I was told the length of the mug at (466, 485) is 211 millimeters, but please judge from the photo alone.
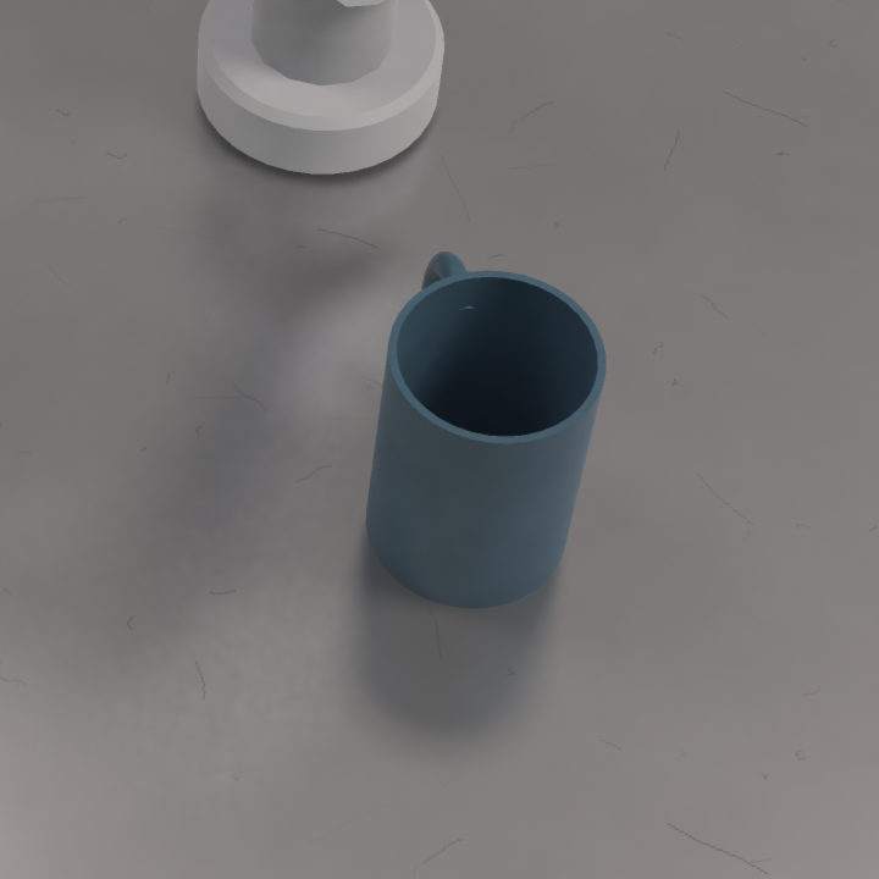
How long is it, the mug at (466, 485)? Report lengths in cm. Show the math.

Distance from the camera ≈ 107.3 cm
Opposite edges: (439, 602), (517, 274)
Span in the image = √((517 − 439)² + (602 − 274)²) = 337 px
Focal length ≈ 2900 px
True span = distance from the camera × span in the image ÷ focal length = 107.3 × 337 ÷ 2900 = 12.5 cm
